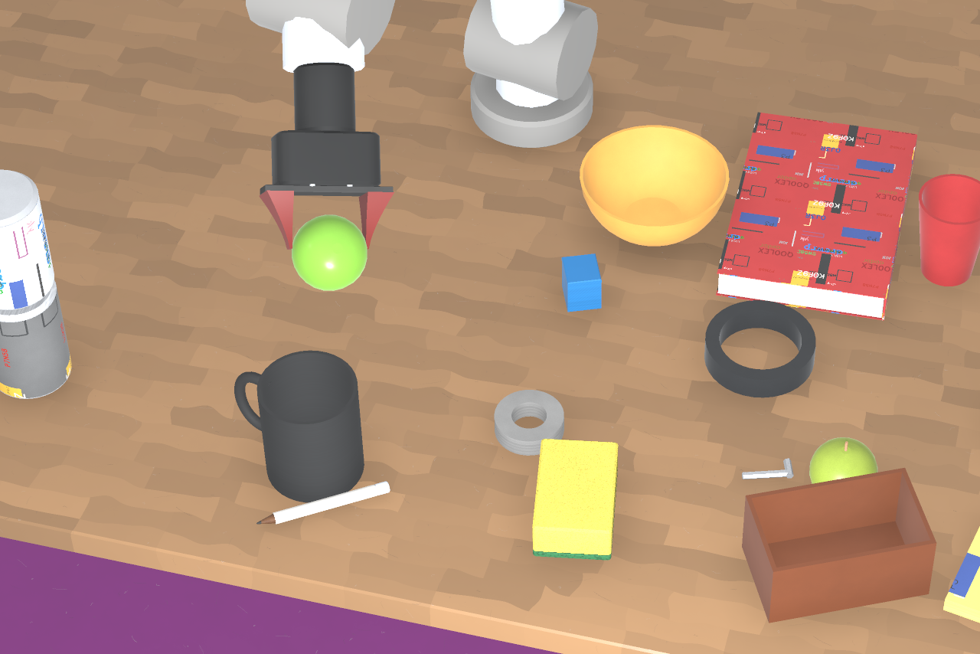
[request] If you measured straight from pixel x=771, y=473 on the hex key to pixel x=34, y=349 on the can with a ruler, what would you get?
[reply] 67 cm
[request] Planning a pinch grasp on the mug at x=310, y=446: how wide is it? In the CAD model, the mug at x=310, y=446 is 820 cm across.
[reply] 820 cm can't be right. It looks like about 9 cm.
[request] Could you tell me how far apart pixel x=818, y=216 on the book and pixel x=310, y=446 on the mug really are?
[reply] 57 cm
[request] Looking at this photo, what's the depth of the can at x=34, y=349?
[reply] 242 cm
